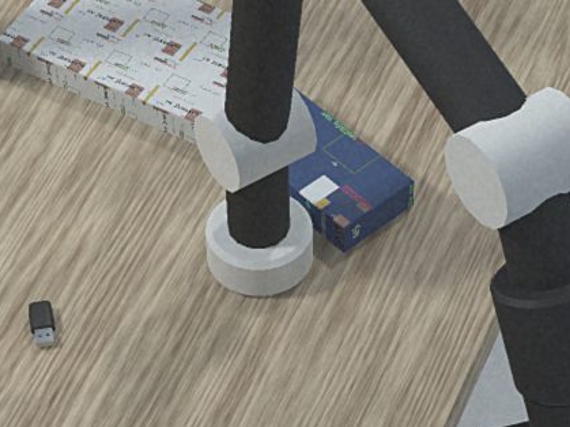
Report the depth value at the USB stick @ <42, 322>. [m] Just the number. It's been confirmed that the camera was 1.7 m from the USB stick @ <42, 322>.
1.7
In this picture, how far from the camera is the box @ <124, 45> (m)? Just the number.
1.86
